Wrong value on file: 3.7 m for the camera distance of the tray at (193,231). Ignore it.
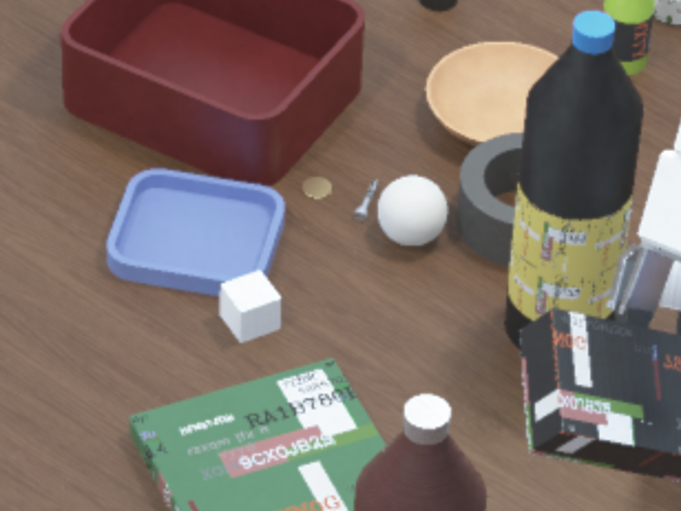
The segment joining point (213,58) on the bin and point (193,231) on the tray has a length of 0.22 m.
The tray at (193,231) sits 2.76 m from the camera.
